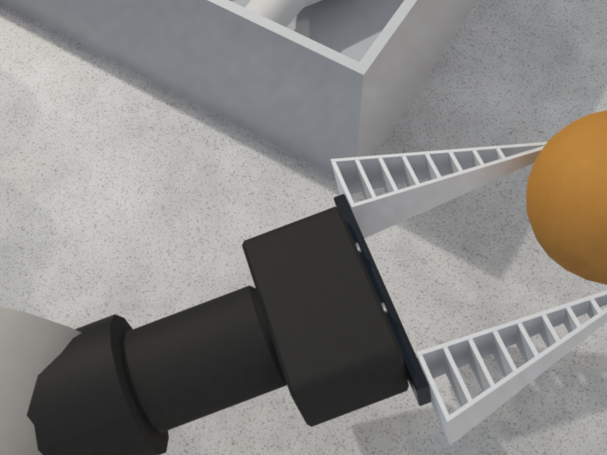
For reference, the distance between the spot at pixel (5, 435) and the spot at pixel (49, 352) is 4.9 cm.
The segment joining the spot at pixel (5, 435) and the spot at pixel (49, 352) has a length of 4.9 cm.
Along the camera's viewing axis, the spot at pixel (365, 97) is 56.4 cm out.
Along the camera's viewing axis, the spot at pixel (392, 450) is 57 cm out.
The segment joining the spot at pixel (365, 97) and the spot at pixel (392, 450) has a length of 25.7 cm.
